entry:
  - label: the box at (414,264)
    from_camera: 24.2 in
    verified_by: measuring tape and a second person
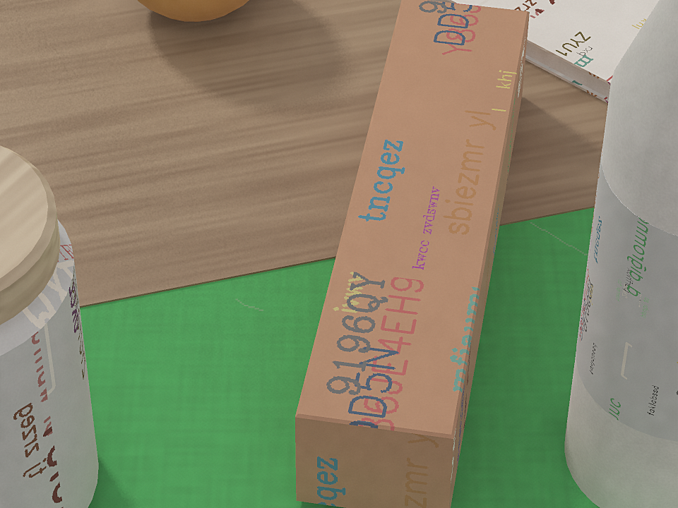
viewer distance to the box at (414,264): 24.2 in
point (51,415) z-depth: 21.5 in
